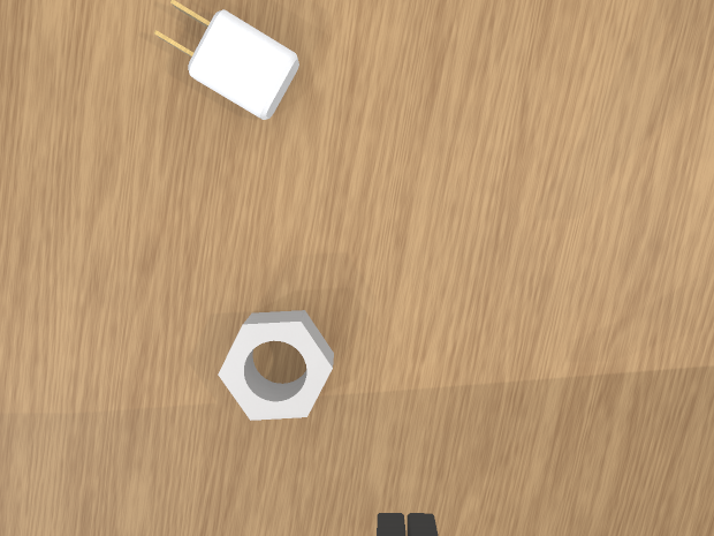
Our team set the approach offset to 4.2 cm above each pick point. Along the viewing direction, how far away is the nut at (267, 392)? 22.3 cm
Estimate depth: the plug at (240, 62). 20.2 cm
